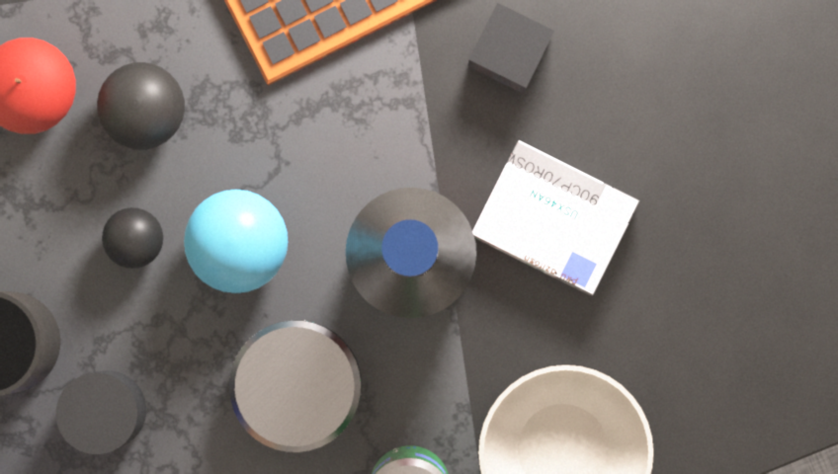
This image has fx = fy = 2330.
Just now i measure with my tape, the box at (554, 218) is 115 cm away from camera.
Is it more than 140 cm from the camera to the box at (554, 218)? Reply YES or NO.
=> NO
